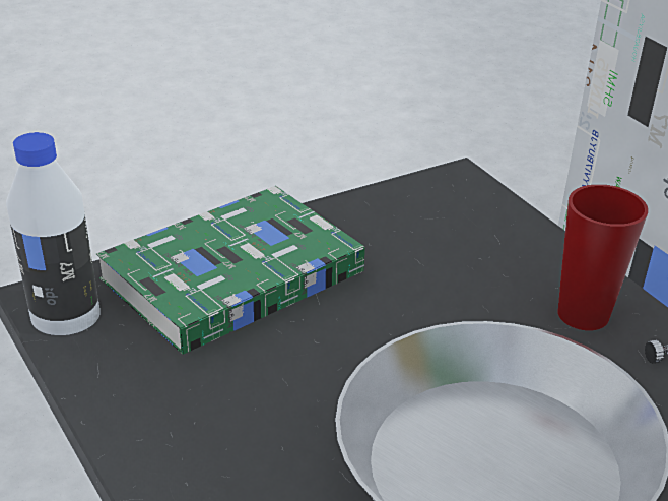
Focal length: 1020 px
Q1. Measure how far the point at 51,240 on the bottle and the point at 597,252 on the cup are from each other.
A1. 17.2 inches

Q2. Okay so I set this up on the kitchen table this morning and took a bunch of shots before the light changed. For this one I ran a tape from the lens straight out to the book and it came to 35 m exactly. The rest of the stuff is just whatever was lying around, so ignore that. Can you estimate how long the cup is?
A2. 4.9 inches

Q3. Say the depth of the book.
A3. About 35.2 inches, going by the photo. Is 35 m a typo?

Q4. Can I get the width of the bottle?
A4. 2.2 inches

